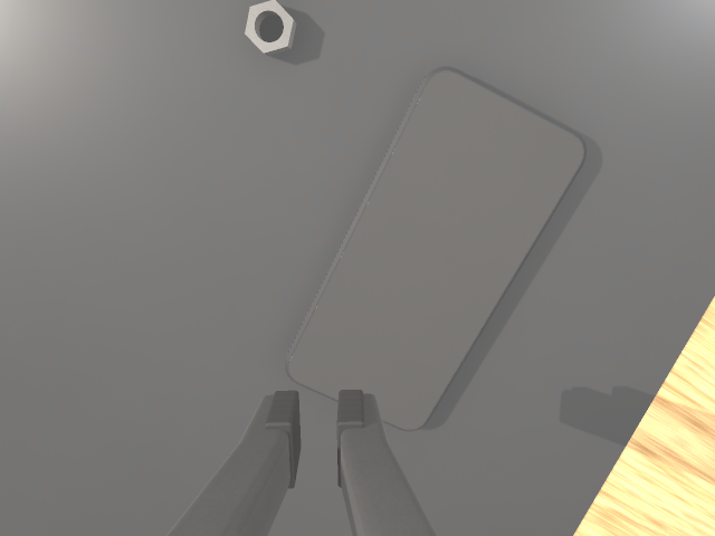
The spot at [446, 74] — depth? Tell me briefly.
Roughly 18.8 cm.
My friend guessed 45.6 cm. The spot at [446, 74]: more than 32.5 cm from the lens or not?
No.
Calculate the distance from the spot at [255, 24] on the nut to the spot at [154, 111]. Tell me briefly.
~5.3 cm
